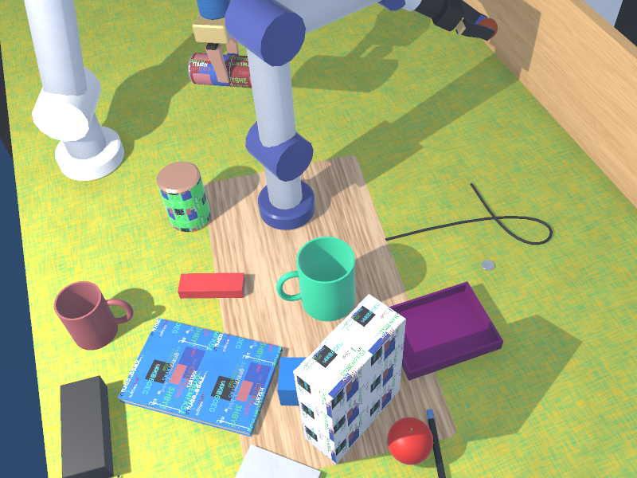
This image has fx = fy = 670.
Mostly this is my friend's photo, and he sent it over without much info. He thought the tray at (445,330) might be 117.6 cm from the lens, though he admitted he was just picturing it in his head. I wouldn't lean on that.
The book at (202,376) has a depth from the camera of 99.7 cm.
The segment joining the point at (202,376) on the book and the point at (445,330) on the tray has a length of 37.7 cm.
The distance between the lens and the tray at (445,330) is 103.6 cm.
